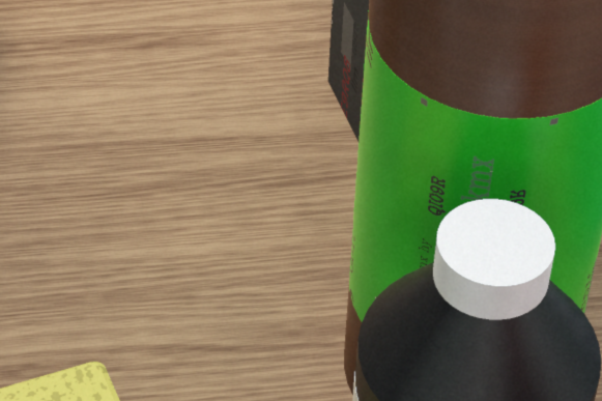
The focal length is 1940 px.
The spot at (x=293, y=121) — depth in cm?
72.8
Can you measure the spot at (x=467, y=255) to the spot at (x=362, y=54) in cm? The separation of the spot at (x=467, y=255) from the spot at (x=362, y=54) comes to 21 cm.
21
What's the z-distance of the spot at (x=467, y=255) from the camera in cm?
48.3
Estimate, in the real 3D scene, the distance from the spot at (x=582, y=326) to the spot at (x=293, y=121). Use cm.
22.7
